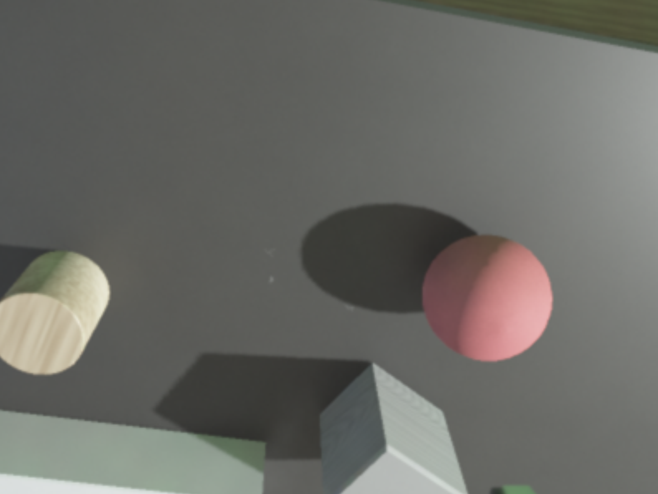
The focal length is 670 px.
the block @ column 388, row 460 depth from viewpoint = 22.5 centimetres
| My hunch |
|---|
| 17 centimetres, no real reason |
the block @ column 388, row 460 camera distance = 22.5 centimetres
